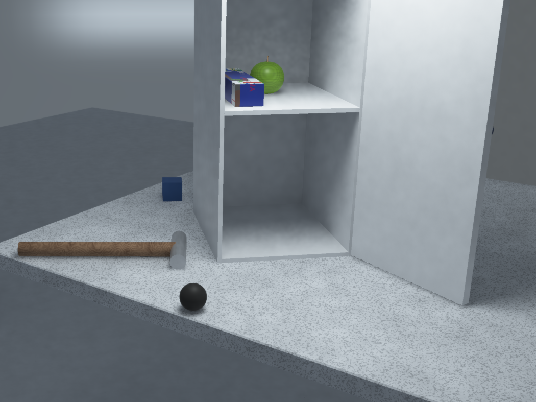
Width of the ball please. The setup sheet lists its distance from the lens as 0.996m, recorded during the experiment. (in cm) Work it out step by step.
Distance from the camera = 99.6 cm (as stated)
Opposite edges: (183, 287), (203, 306)
Span in the image = √((203 − 183)² + (306 − 287)²) = 28 px
Focal length ≈ 710 px
Physical span = distance from the camera × span in the image ÷ focal length = 99.6 × 28 ÷ 710 = 3.9 cm
